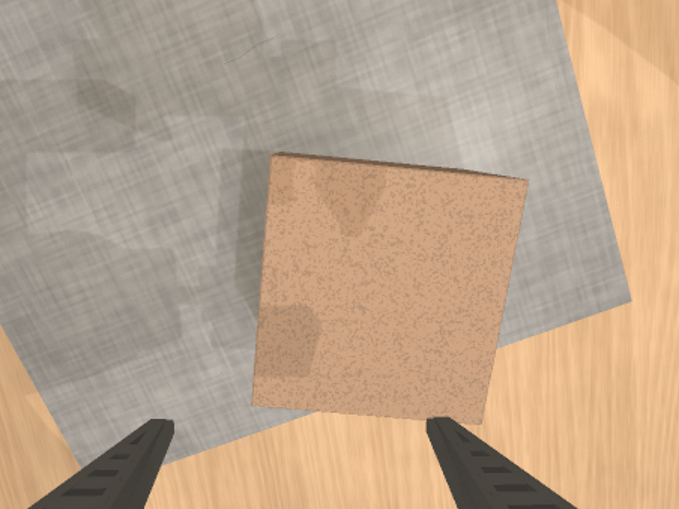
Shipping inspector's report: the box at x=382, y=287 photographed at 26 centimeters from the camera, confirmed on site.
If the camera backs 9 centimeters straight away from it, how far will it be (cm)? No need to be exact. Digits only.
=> 35
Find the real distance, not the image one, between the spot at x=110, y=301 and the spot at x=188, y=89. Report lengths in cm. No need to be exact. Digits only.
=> 18
